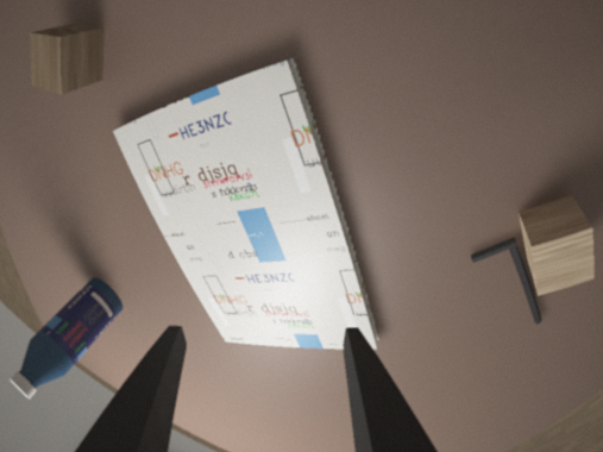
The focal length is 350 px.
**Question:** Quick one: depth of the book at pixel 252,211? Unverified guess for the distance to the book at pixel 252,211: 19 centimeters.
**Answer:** Roughly 23.1 centimeters from the viewpoint.

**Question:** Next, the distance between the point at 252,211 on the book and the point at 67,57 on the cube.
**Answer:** Roughly 16.8 centimeters in a straight line.

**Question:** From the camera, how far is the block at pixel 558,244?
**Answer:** It's about 14.8 centimeters away.

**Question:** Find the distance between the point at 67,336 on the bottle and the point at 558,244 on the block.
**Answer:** The distance is about 43.3 centimeters.

